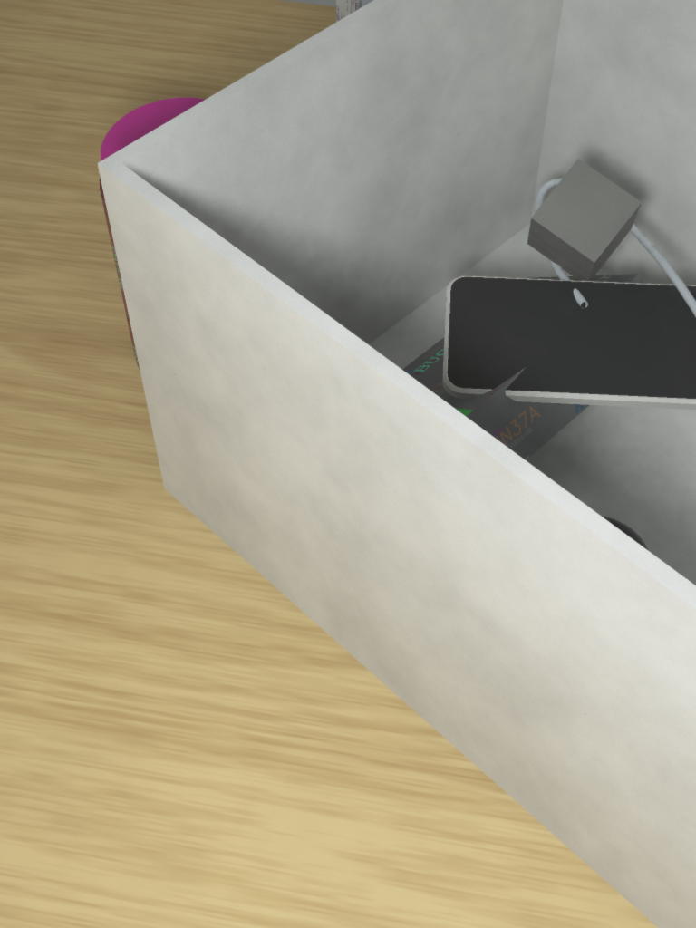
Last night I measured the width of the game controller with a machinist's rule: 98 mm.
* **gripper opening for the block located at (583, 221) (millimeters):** 43
